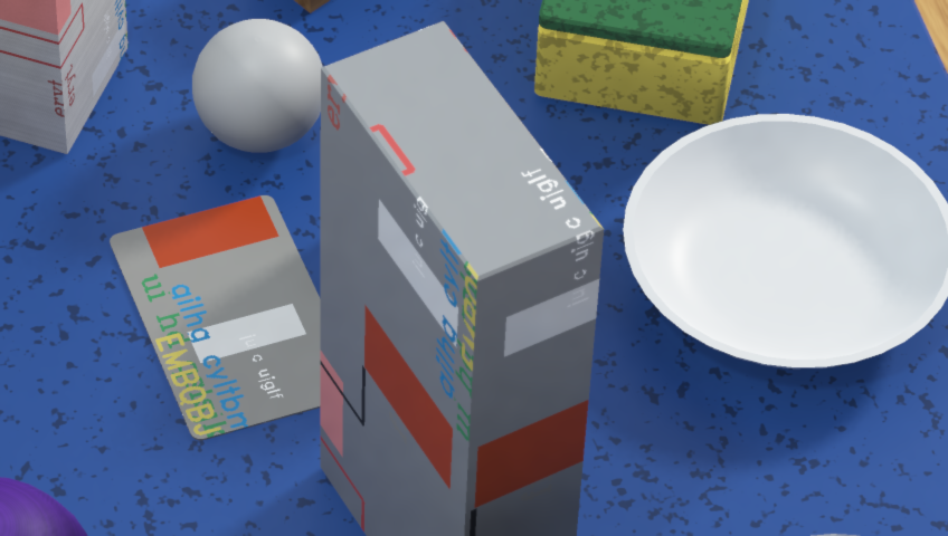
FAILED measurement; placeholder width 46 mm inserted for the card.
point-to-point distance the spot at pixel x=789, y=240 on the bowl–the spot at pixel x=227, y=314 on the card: 177 mm
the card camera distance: 1134 mm
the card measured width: 54 mm
